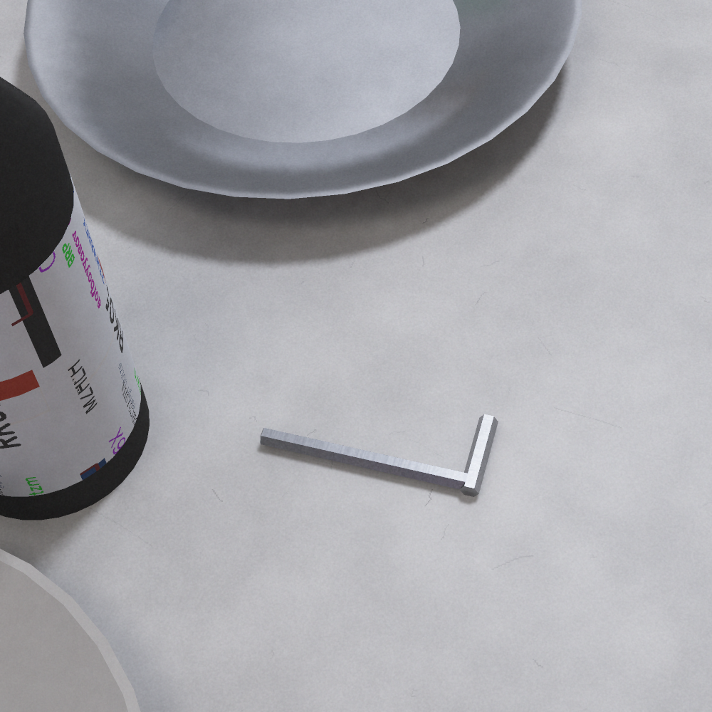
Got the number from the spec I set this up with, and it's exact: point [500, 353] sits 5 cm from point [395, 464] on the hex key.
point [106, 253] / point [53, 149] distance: 13 cm.
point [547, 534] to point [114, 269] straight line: 16 cm.
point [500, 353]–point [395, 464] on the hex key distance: 5 cm.
